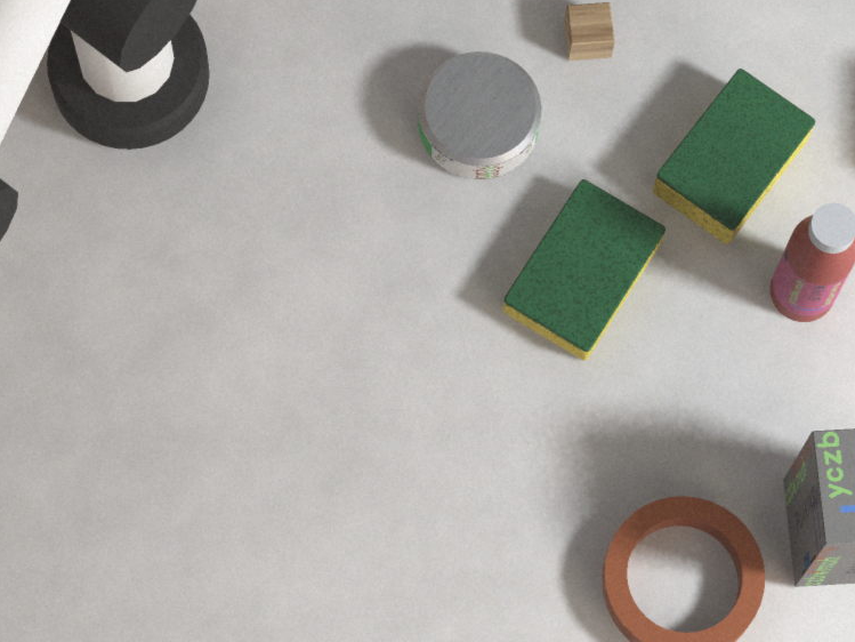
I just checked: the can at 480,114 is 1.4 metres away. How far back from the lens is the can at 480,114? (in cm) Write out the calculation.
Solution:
Depth = 140.0 cm (your figure)
No estimate is needed, so the answer is 140.0 cm.
